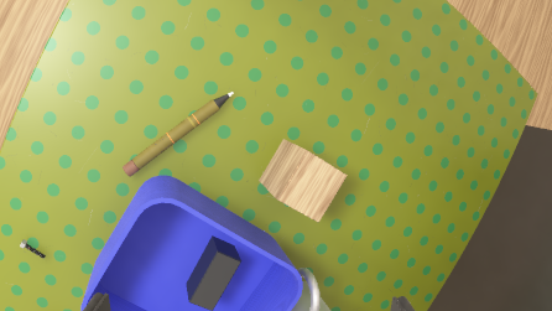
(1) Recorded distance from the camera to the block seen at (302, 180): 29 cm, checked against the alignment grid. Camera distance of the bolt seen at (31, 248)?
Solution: The camera is 29.4 cm from the bolt seen at (31, 248).
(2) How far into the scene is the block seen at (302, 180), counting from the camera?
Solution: From what you told me, 29 cm.
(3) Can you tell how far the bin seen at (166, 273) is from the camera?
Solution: 33.3 cm.
